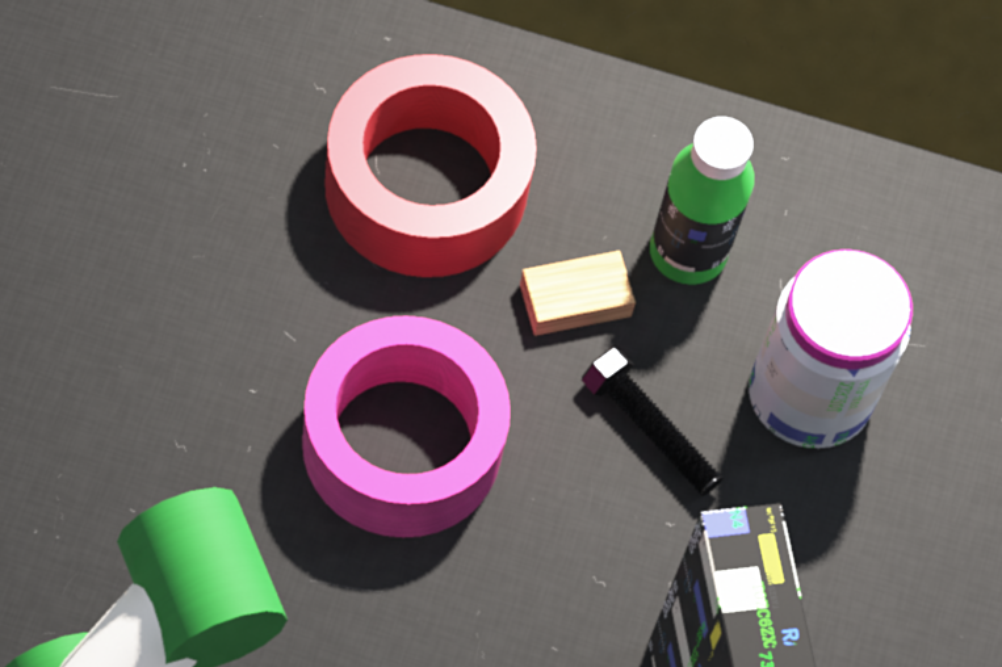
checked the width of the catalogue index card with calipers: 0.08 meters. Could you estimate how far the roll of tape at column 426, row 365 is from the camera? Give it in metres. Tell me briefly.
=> Depth: 1.59 meters.
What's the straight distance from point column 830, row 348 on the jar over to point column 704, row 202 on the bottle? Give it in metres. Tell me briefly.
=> Approximately 0.11 meters.
